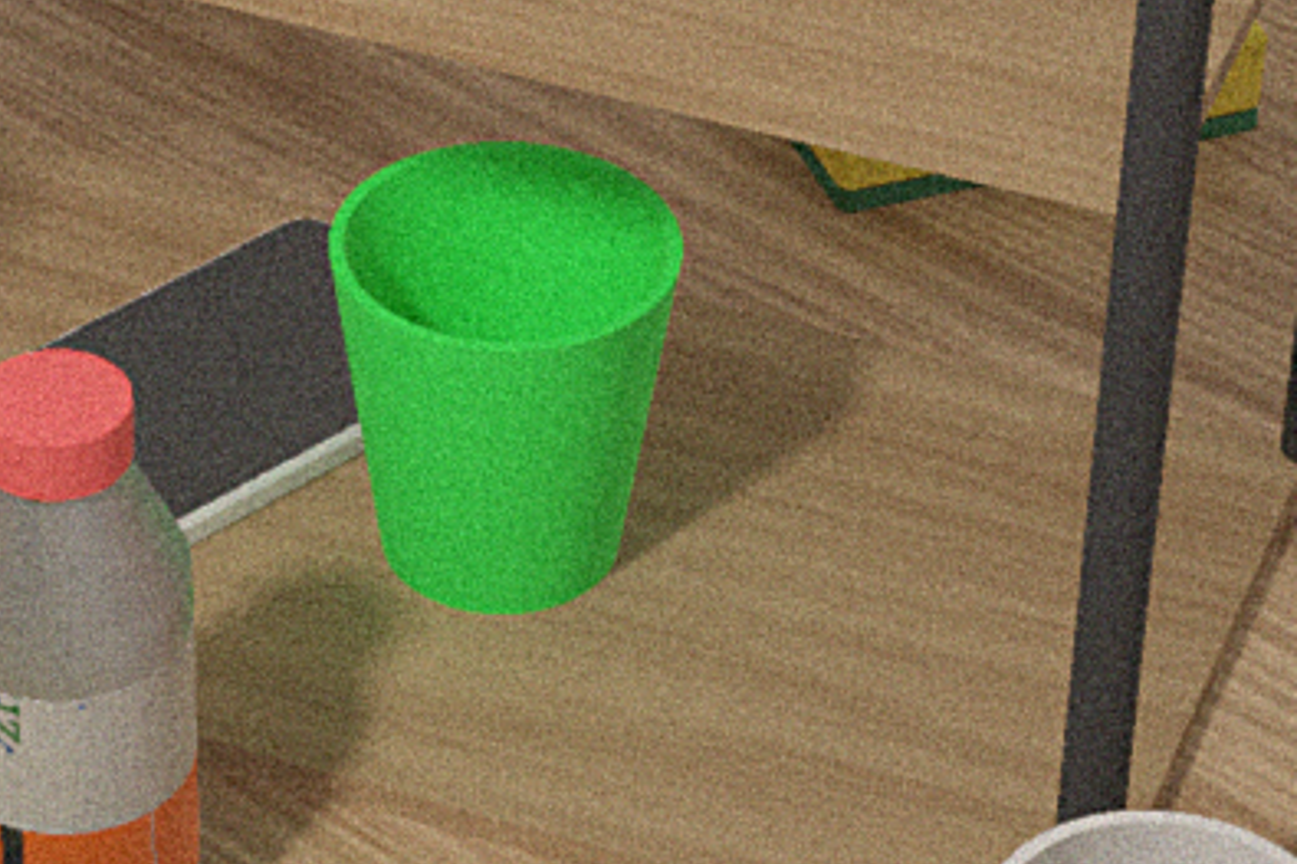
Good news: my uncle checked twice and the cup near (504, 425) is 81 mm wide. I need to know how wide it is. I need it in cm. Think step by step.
Physical span ≈ 8.1 cm (from the question)
No estimate is needed, so the answer is 8.1 cm.
